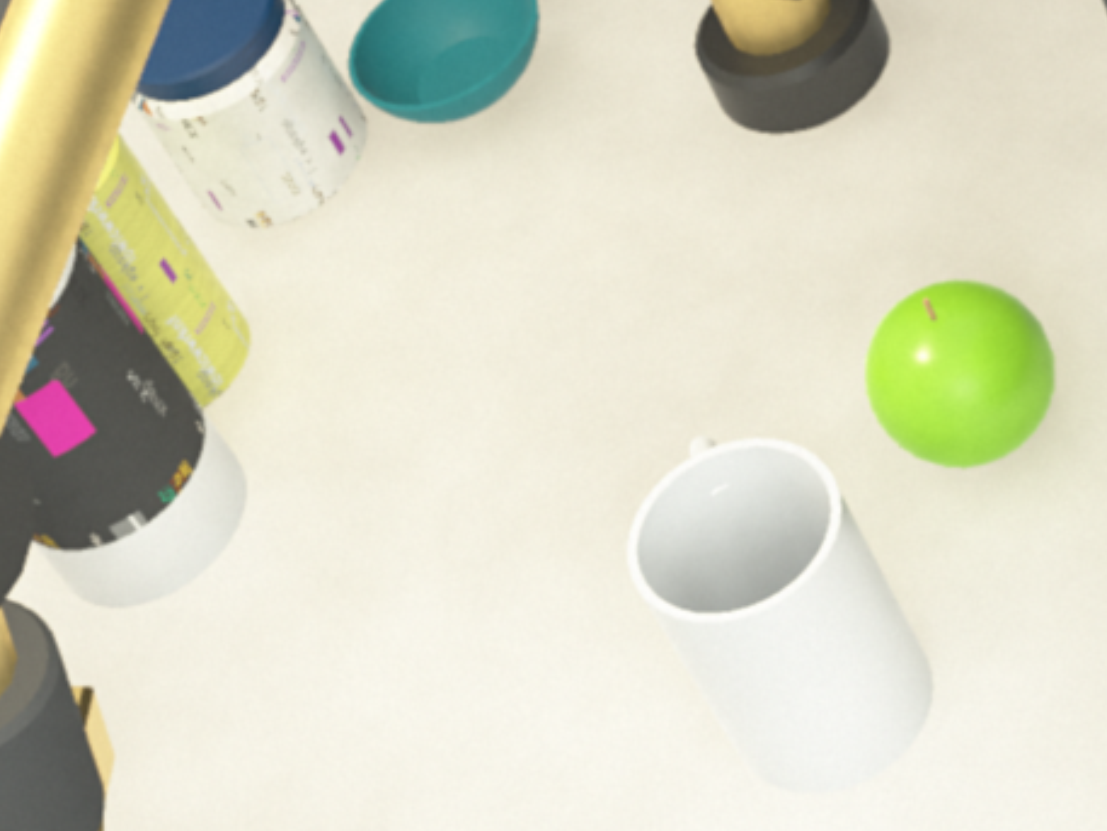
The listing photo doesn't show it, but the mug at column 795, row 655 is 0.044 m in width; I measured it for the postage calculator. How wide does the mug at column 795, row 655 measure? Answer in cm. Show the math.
Actual size = 4.4 cm, as given
Answer: 4.4 cm
